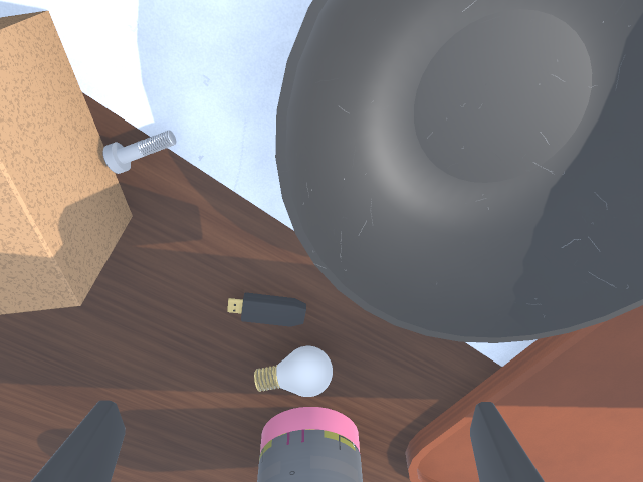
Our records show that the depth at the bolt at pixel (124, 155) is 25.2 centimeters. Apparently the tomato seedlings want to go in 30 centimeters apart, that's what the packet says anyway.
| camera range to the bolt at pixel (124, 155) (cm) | 25.2 |
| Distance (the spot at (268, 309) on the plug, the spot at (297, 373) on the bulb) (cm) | 4.7 |
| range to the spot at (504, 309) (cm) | 26.9 |
